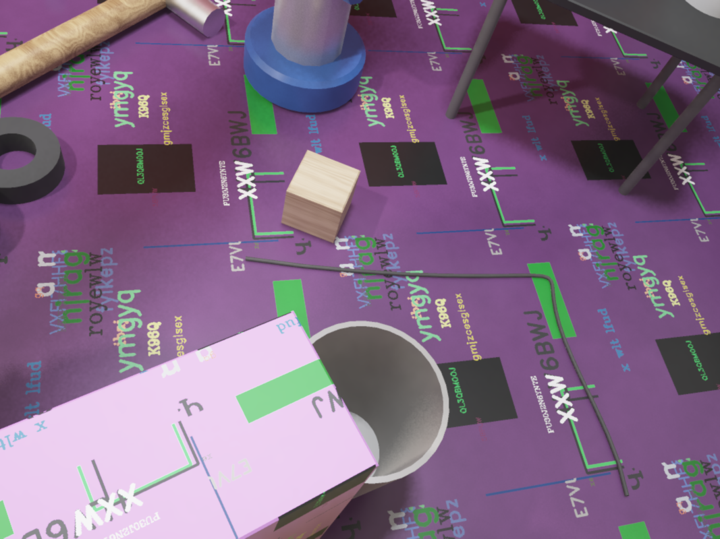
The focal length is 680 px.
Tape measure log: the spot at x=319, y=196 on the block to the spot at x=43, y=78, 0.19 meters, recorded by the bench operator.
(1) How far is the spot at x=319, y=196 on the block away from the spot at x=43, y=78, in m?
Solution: 0.19 meters, as you mentioned.
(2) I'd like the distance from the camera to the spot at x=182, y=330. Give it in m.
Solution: It's 0.351 meters away.
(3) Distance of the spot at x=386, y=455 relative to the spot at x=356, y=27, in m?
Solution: I get 0.317 meters.
